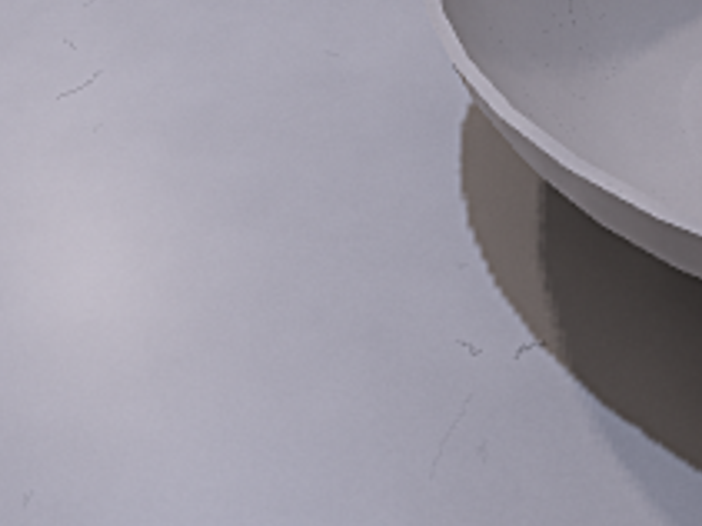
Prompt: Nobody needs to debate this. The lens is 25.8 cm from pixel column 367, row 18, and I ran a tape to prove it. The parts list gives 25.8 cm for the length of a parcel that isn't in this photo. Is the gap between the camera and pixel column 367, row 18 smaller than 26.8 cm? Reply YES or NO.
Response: YES.

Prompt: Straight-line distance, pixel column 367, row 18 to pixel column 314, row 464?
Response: ~12.6 cm.

